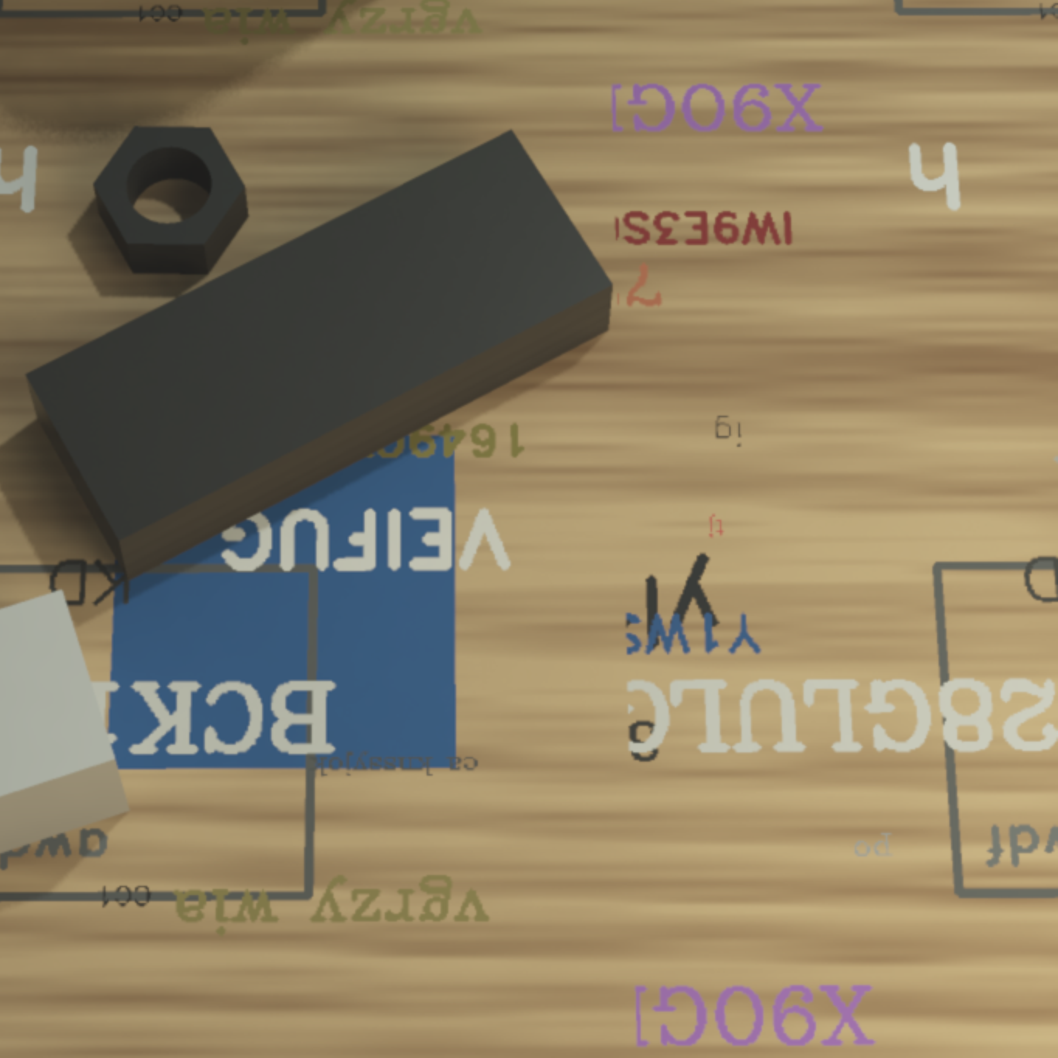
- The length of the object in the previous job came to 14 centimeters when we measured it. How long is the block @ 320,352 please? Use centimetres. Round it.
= 11
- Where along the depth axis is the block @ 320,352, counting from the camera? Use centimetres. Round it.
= 65
